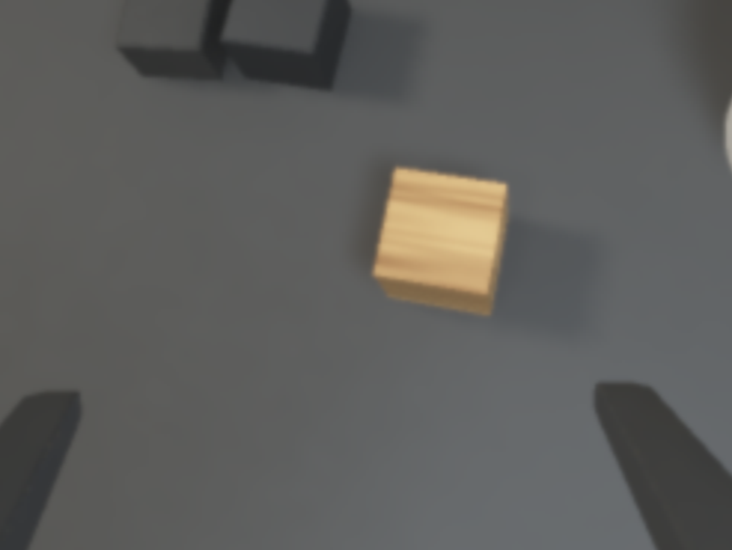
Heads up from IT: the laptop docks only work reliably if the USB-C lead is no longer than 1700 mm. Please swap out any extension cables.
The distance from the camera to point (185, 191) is 389 mm.
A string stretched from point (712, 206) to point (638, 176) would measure 28 mm.
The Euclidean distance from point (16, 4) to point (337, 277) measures 201 mm.
